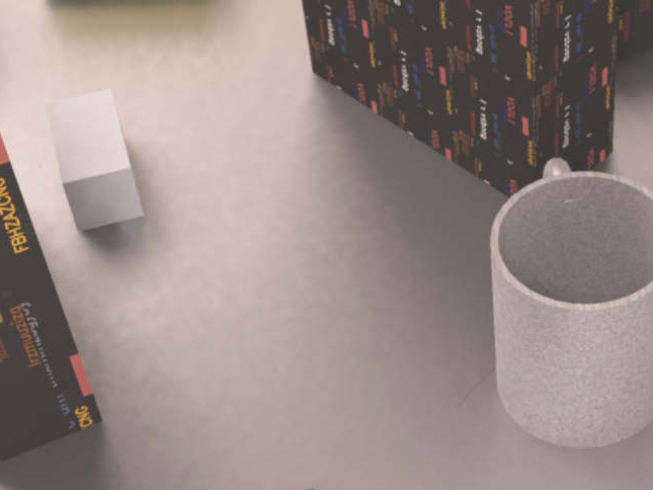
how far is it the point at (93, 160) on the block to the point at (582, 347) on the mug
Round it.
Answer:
~11 inches
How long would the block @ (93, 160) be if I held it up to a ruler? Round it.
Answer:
~3 inches
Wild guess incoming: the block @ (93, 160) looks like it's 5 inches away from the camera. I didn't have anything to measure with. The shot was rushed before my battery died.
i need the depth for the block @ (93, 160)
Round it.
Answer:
~32 inches
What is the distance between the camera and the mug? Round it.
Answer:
~27 inches
